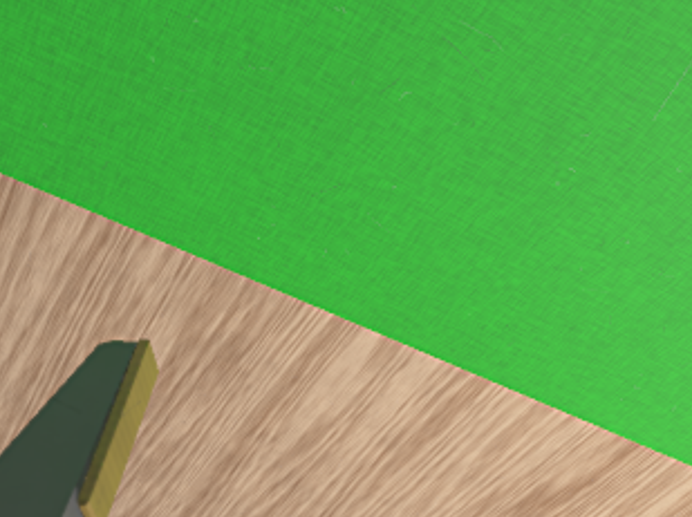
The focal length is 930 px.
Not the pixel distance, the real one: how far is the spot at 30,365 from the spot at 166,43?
Approximately 48.7 in
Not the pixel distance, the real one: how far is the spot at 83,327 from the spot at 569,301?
Approximately 43.6 in
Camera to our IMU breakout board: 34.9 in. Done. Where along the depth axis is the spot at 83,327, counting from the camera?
Approximately 59.7 in
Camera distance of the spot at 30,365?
Approximately 62.5 in
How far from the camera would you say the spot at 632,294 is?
Approximately 21.3 in
